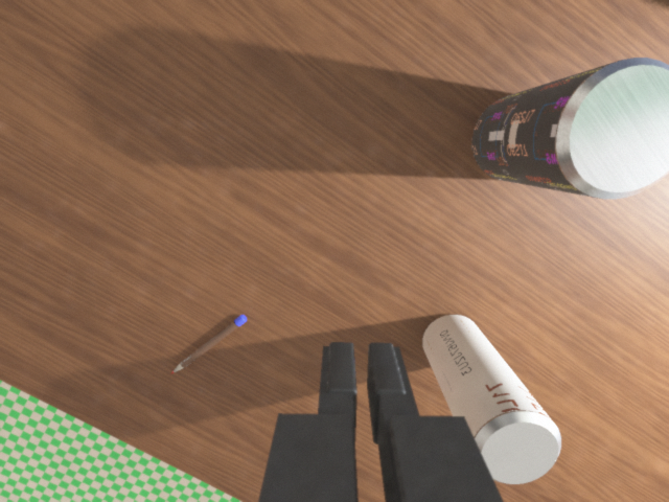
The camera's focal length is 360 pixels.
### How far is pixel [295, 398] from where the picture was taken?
0.357 metres.

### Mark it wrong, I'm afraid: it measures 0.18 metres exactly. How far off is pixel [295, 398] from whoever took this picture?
0.18 metres.

